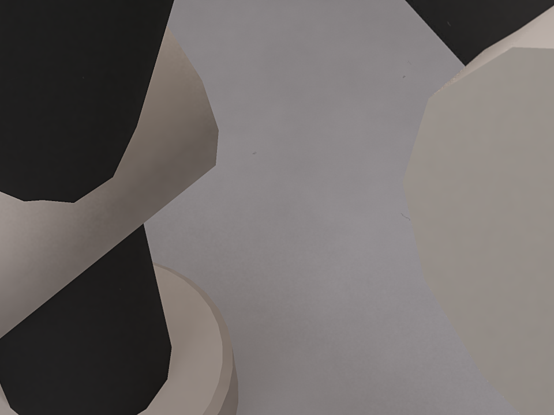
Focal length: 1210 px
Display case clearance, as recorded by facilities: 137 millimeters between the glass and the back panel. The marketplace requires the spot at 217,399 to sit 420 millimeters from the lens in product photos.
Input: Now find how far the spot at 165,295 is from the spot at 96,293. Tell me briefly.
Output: Measured in 3D, the distance from the spot at 96,293 to the spot at 165,295 is 106 millimeters.
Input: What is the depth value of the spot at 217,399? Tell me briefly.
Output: The range from the camera to the spot at 217,399 is 511 millimeters.
